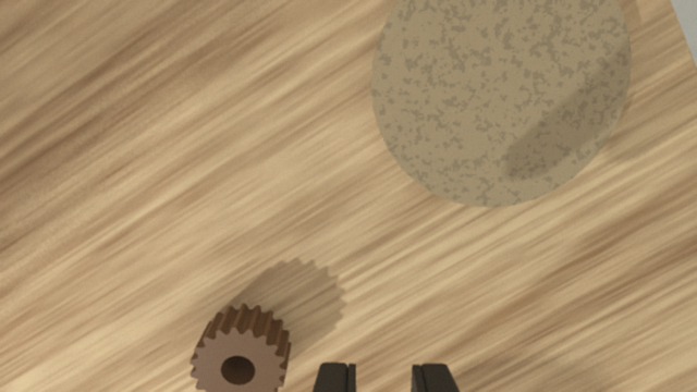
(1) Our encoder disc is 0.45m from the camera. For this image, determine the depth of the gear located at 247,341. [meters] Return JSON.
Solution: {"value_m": 0.17}
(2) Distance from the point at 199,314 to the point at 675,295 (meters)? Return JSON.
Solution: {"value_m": 0.21}
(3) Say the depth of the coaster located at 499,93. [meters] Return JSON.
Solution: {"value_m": 0.17}
